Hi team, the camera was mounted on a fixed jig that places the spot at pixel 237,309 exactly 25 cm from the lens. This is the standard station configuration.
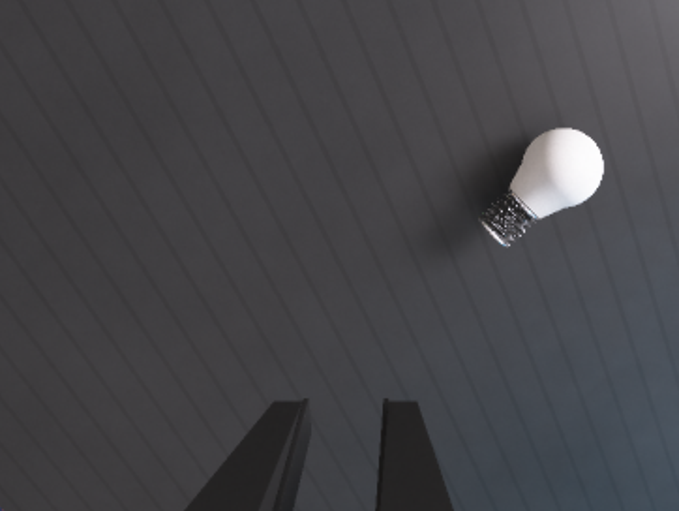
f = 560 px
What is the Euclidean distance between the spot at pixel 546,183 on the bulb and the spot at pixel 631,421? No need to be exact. 14 cm.
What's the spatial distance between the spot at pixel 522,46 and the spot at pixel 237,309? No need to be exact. 16 cm.
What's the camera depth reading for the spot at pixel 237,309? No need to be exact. 25 cm.
